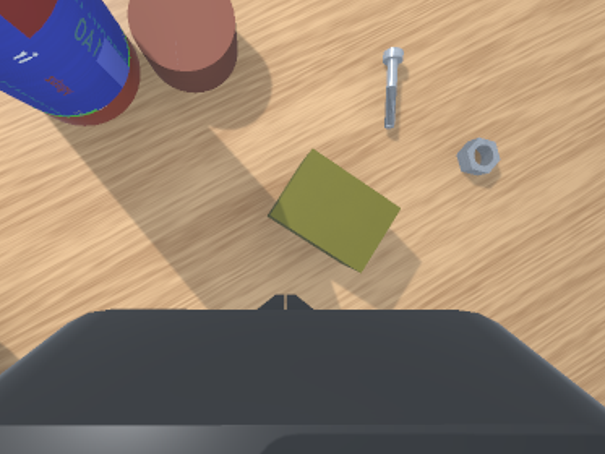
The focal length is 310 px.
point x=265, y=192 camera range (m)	0.182
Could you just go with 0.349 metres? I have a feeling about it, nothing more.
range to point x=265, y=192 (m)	0.182
